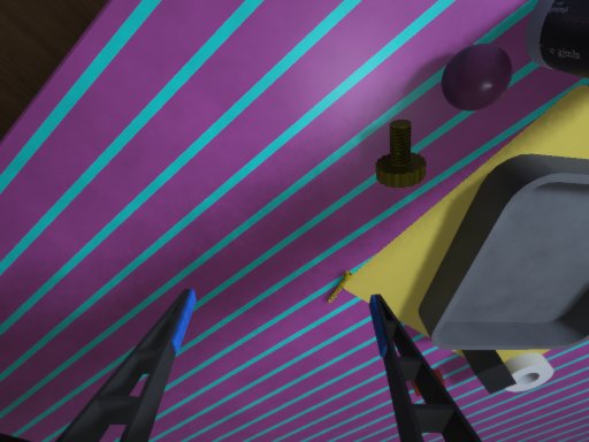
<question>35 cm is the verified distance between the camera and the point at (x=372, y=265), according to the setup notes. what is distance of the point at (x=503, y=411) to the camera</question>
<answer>~59 cm</answer>
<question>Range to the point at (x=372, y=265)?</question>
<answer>35 cm</answer>
